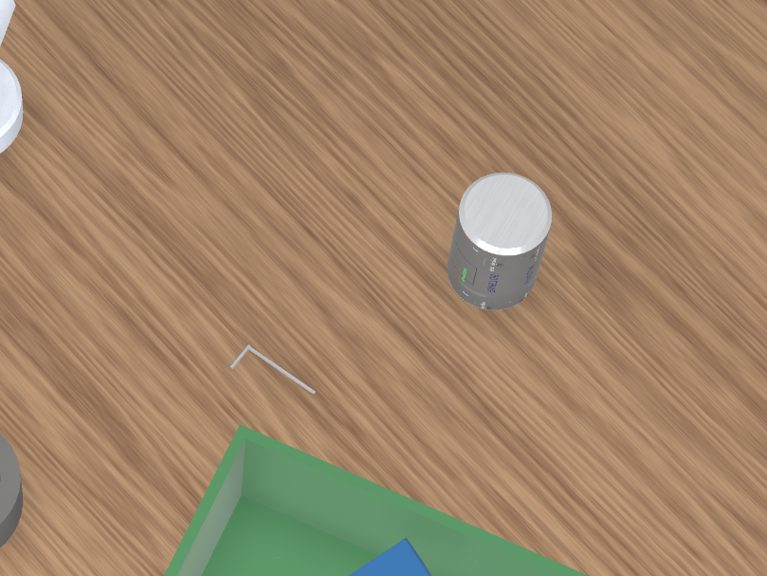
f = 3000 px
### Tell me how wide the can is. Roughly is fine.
7 centimetres

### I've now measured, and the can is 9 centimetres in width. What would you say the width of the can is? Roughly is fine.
9 centimetres

